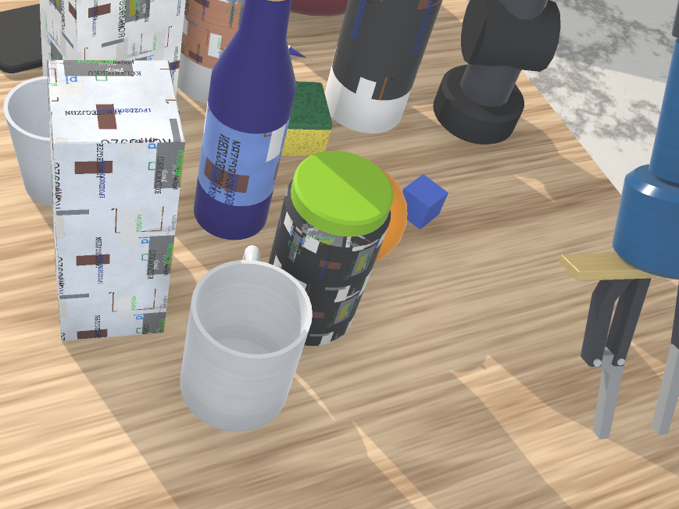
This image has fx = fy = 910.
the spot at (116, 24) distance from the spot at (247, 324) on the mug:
0.258 m.
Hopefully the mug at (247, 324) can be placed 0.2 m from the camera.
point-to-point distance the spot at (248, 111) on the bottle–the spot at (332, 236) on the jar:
0.111 m.
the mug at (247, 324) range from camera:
0.642 m.
